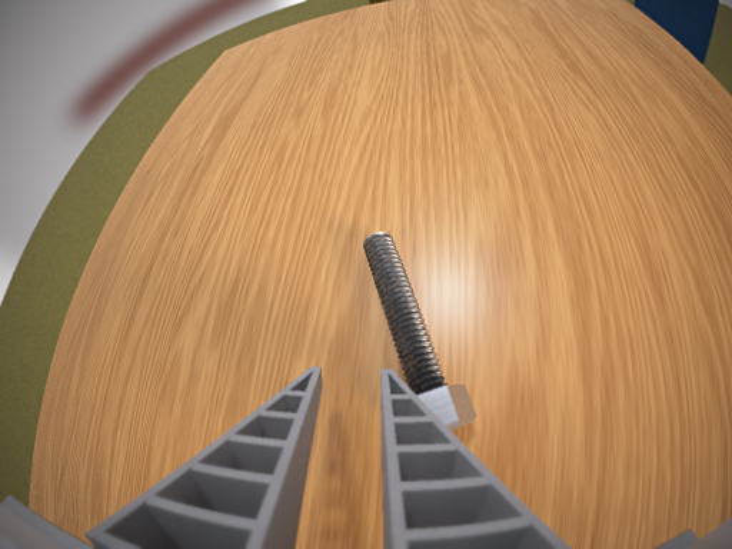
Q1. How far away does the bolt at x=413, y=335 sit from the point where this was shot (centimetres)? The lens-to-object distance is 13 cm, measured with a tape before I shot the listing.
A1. 13 cm

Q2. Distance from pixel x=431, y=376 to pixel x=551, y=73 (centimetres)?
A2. 25 cm

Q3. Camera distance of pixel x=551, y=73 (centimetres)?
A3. 21 cm

